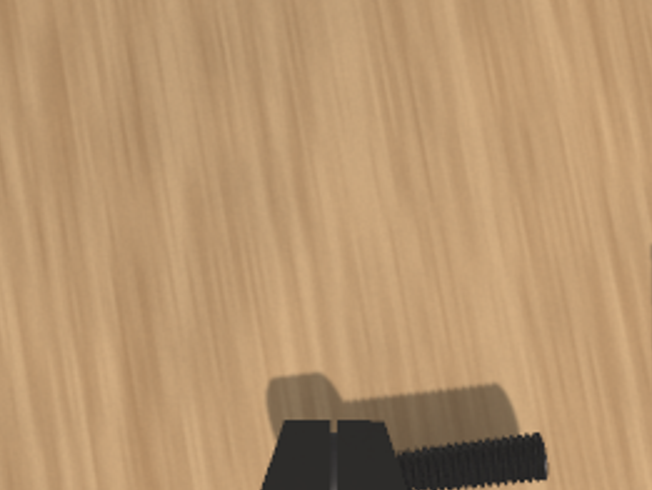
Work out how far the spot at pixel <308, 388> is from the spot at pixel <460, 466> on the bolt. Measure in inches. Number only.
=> 1.1
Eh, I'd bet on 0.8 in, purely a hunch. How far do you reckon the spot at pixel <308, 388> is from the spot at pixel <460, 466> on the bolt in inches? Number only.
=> 1.1
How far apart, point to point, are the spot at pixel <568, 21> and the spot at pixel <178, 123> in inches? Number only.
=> 2.7
